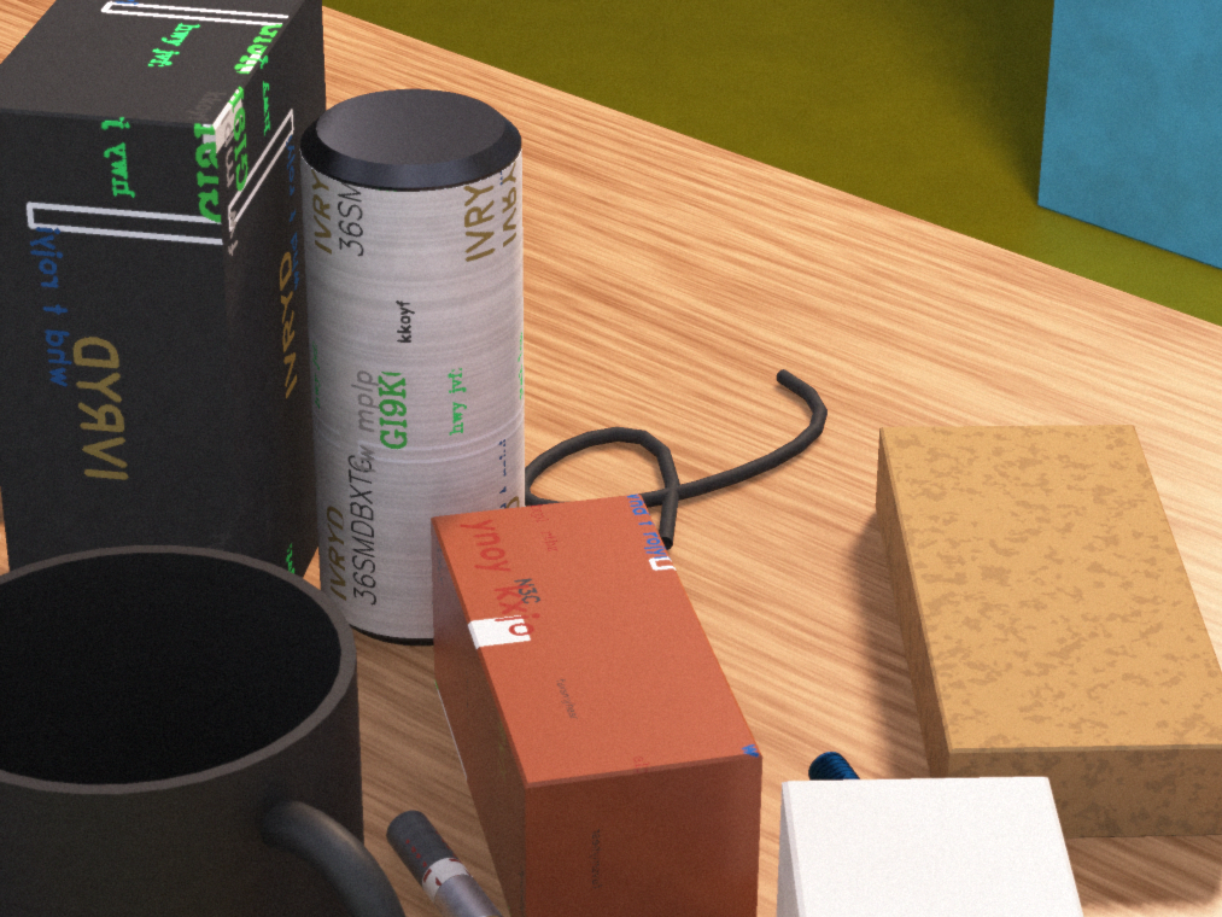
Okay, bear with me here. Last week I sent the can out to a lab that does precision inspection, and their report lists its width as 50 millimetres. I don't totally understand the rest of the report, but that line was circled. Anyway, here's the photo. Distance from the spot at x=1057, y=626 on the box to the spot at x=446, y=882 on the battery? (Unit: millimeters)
161
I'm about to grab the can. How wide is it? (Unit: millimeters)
50
